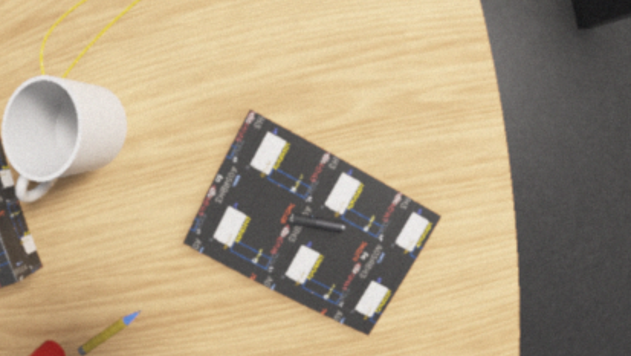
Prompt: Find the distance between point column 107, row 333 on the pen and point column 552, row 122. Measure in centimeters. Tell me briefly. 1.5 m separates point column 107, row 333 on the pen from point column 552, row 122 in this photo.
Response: 150 cm, going by the figure you gave.

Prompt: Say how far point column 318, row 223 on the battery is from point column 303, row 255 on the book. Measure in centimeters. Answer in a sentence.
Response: It comes to 3.7 cm.

